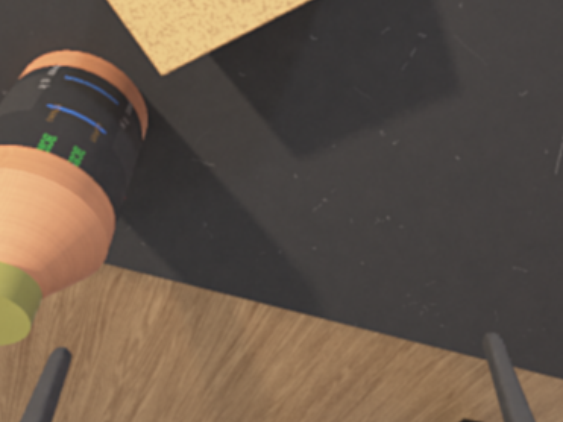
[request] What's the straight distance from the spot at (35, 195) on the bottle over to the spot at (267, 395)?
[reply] 2.182 meters
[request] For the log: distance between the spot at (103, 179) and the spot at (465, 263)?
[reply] 0.251 meters
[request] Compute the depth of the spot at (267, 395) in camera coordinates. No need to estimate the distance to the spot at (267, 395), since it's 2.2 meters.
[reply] 2.2 meters
